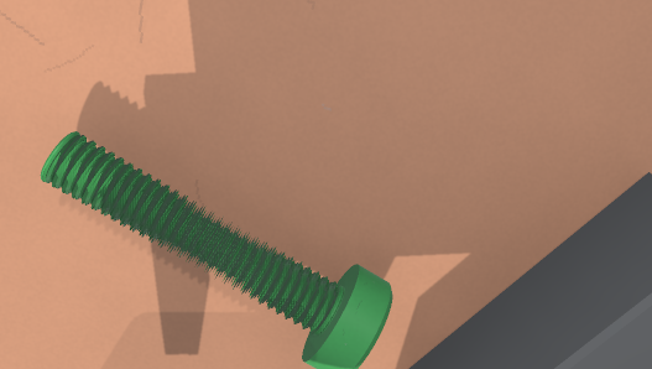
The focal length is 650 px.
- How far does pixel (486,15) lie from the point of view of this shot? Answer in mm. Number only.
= 107
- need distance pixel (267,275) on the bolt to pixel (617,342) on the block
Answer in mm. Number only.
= 56
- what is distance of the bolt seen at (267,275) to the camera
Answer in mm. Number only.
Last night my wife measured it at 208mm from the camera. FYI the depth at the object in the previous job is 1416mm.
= 208
